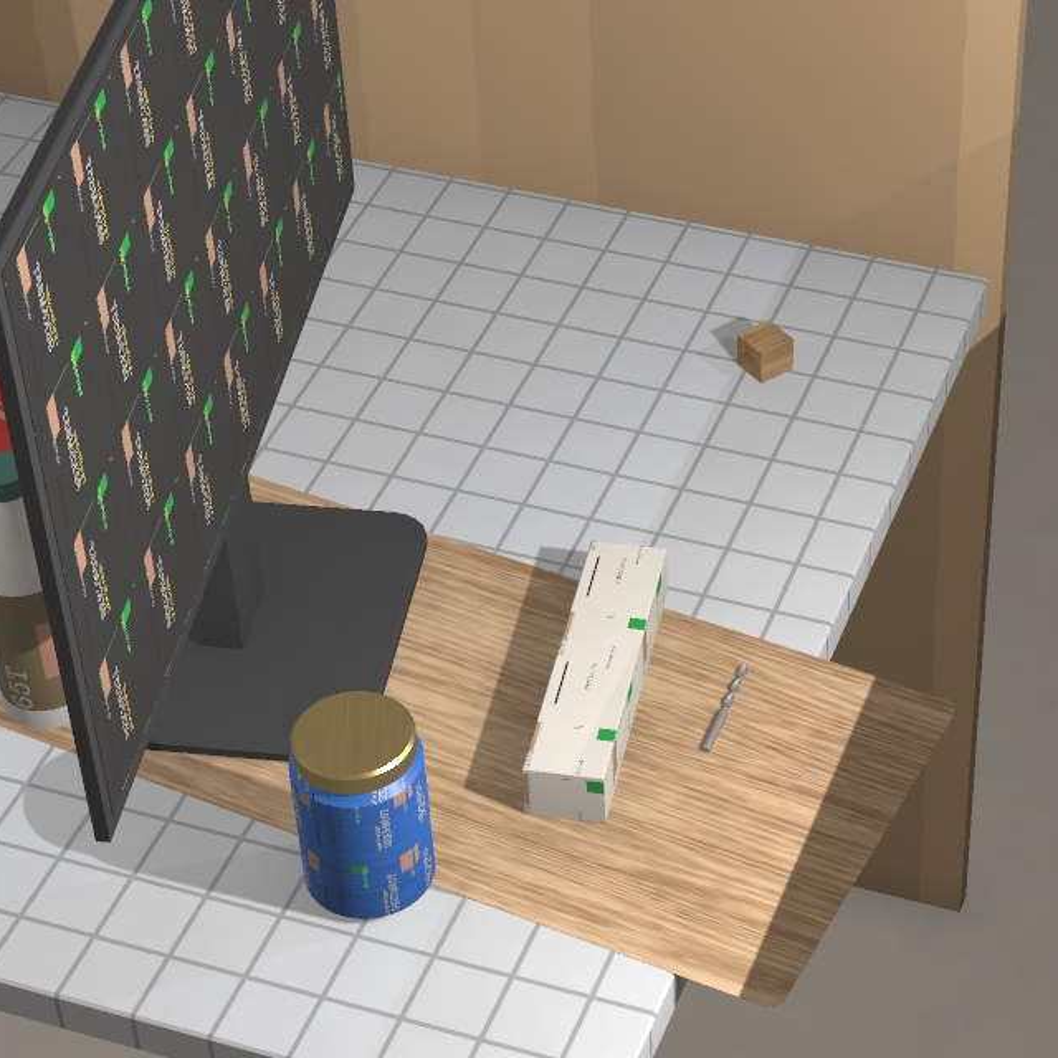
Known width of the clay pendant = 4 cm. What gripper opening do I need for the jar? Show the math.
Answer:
Distance from the camera ~ 162.3 cm
Edge pixels: (295, 814), (427, 795)
Apparent span = sqrt((427 - 295)**2 + (814 - 795)**2) = 133 px
Focal length ~ 3000 px
Actual span = distance from the camera * apparent span / focal length = 162.3 * 133 / 3000 = 7.2 cm
